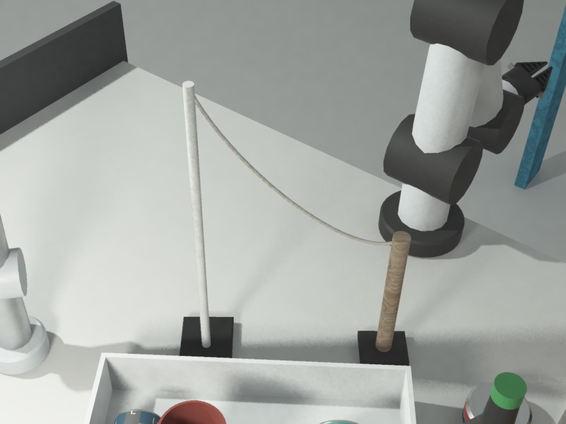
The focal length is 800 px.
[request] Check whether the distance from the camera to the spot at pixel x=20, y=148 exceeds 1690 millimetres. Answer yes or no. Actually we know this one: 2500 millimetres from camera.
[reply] yes
